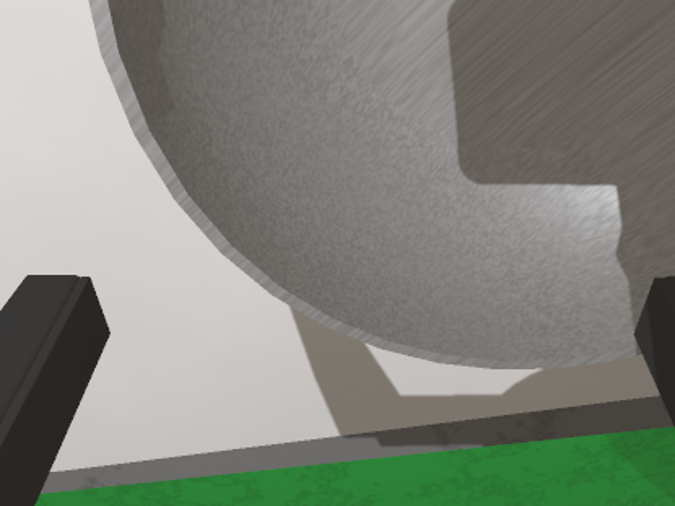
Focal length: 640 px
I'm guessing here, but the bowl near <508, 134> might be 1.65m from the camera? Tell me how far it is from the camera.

0.165m from the camera.

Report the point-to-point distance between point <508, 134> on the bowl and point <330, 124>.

About 0.047m.

